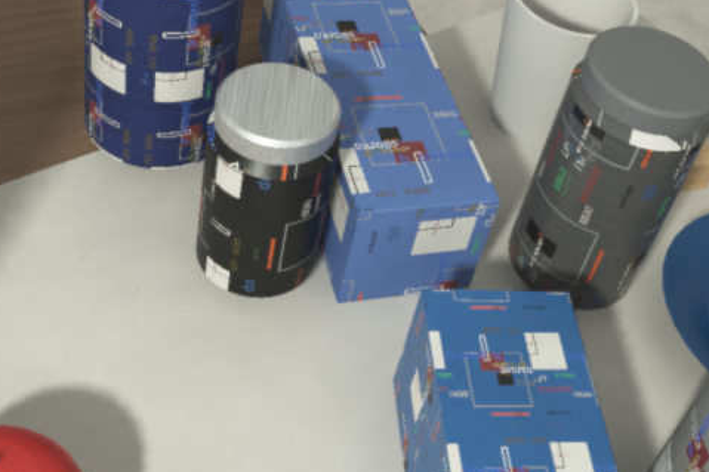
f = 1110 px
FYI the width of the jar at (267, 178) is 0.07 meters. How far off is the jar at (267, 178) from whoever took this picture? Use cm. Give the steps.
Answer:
Actual size = 7.0 cm, as given
Edges: (203, 173), (330, 187)
Size in the image = sqrt((330 - 203)^2 + (187 - 173)^2) = 128 px
Depth = focal length * actual size / size in the image = 1110 * 7.0 / 128 = 60.7 cm
